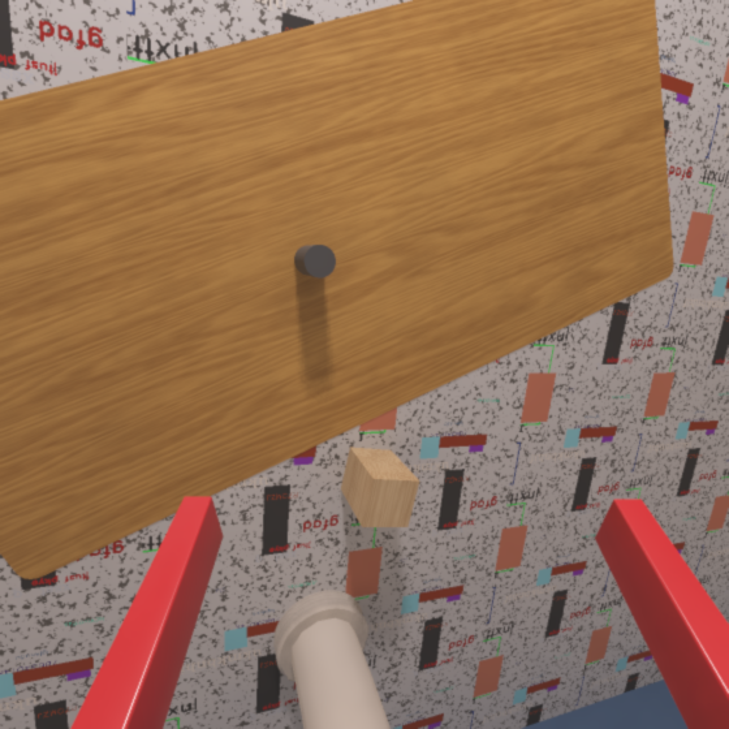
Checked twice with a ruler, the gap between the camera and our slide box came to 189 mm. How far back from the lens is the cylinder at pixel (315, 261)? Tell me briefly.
Depth: 305 mm.
